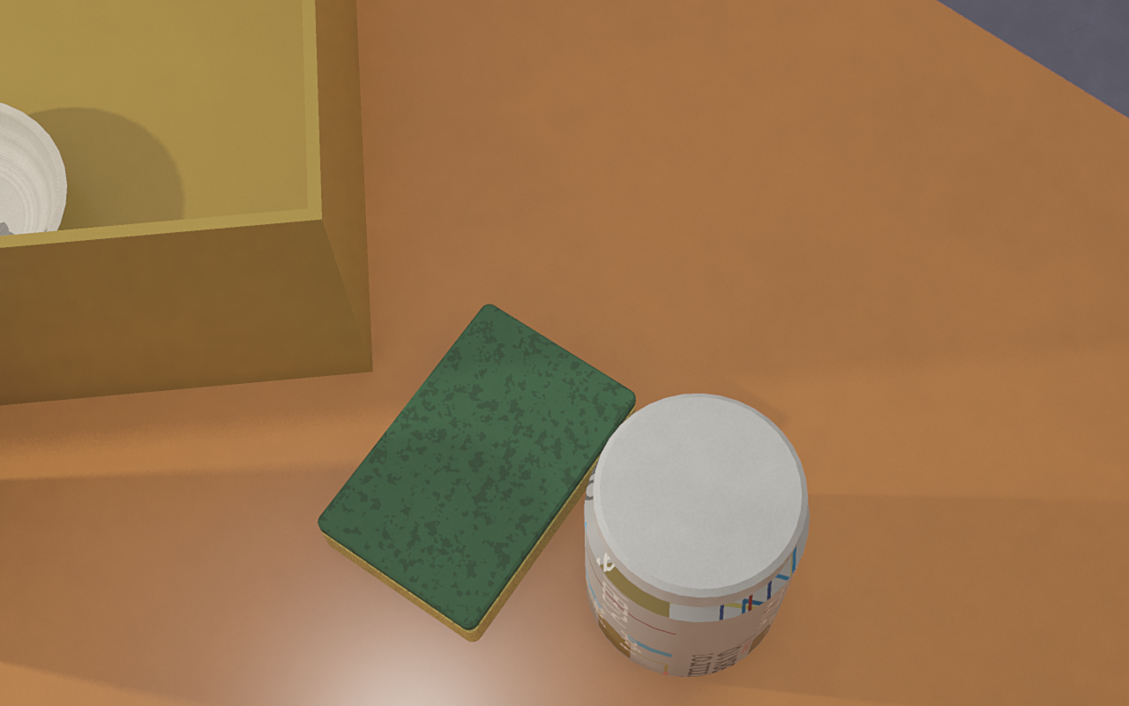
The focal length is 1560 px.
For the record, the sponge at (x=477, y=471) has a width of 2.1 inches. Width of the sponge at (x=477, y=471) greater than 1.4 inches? Yes.
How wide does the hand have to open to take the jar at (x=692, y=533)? 2 inches.
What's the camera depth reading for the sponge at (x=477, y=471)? 16.5 inches.
